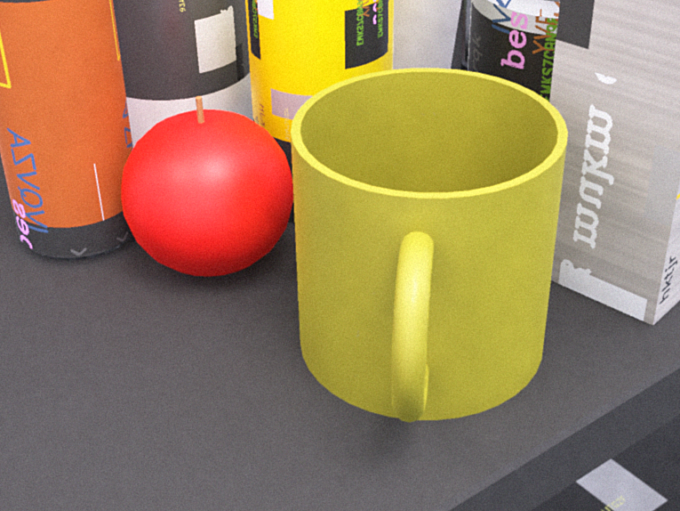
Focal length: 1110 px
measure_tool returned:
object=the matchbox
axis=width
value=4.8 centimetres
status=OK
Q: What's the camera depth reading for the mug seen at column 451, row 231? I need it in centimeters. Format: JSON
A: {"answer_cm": 33.6}
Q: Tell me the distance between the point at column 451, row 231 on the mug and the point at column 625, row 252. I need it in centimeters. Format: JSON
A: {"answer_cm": 10.5}
